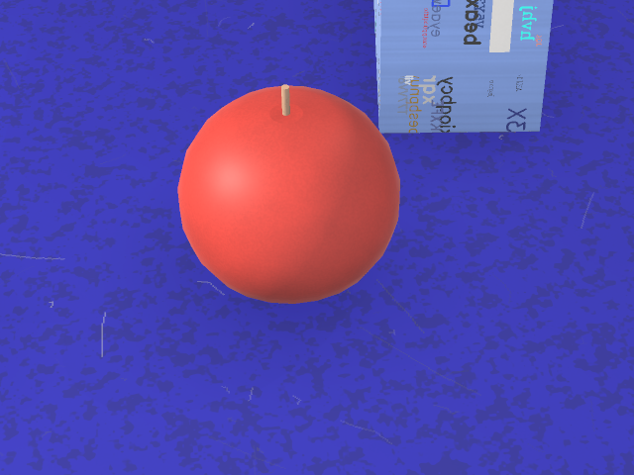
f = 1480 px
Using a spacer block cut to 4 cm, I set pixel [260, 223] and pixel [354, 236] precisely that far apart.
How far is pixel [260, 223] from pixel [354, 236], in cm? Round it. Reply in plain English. The stated value is 4 cm.
